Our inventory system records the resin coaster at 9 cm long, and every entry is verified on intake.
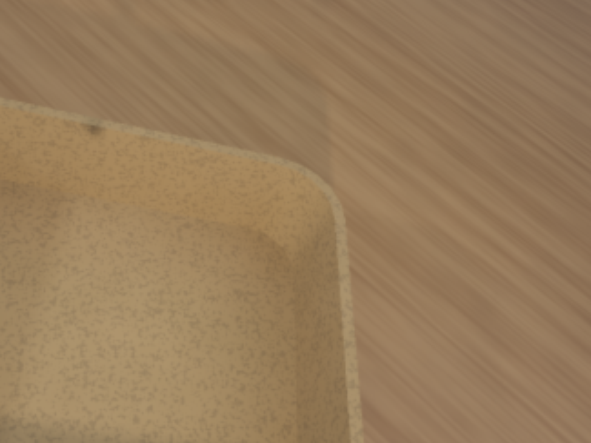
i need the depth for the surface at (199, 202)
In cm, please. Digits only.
29.4

